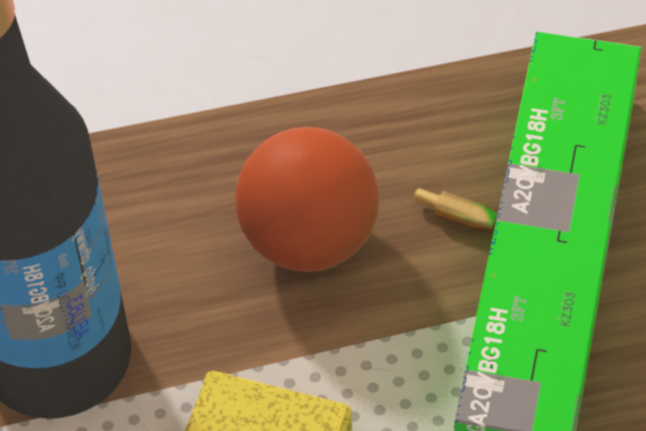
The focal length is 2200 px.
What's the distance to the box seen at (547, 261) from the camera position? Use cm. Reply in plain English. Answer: Around 85.2 centimeters.
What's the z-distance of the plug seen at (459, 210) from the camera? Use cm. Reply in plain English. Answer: Estimated at 90 centimeters.
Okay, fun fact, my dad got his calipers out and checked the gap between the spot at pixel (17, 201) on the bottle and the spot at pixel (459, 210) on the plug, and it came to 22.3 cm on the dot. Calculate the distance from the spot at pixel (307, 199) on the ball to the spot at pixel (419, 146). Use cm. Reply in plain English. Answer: It comes to 9.3 centimeters.
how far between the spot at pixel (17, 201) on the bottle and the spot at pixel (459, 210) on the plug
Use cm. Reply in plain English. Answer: It's 22.3 centimeters.
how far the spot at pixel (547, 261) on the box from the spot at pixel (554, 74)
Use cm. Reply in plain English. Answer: I get 9.1 centimeters.
